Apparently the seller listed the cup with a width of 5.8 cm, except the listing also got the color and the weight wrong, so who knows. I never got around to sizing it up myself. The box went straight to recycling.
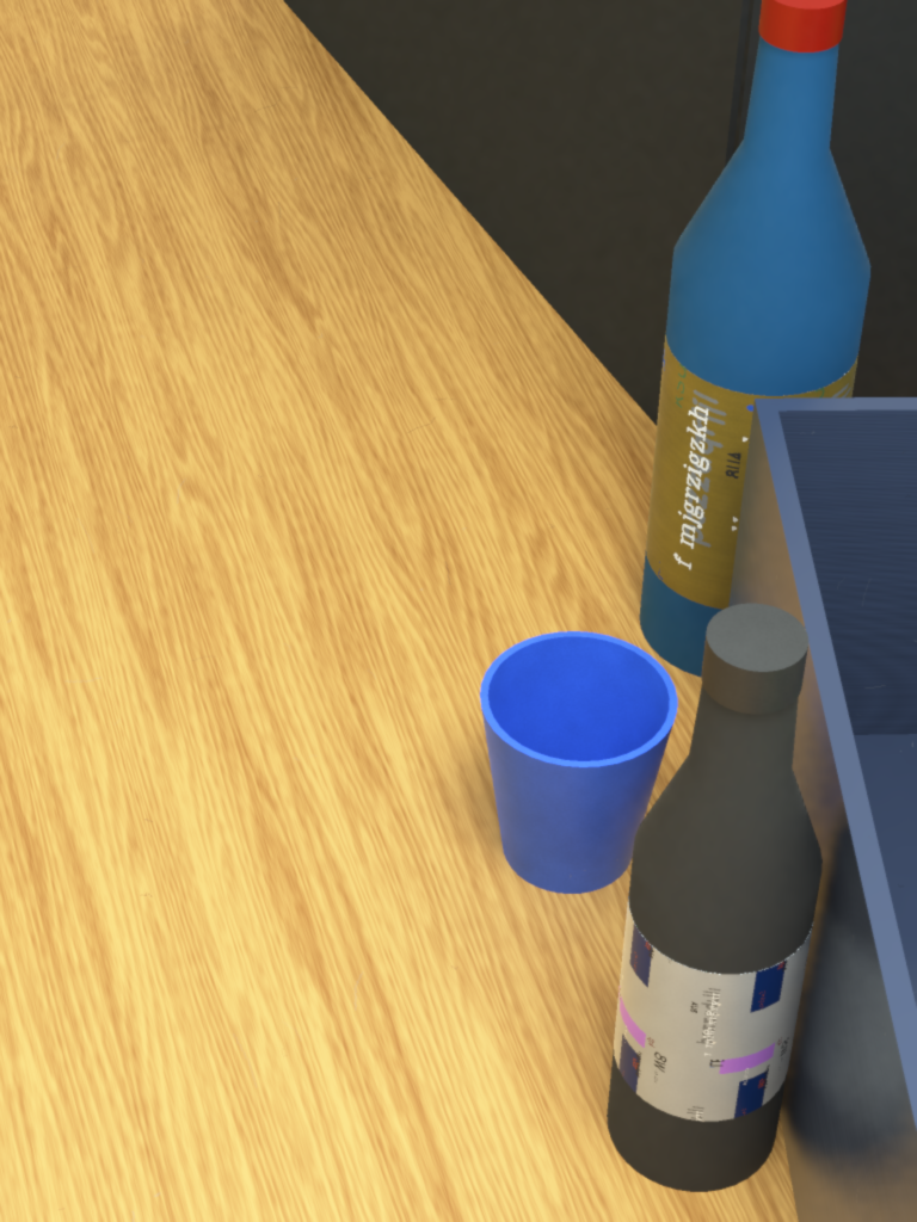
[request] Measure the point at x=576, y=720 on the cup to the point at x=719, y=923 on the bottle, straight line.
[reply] ~21.6 cm.
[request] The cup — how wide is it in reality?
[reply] ~6.6 cm.
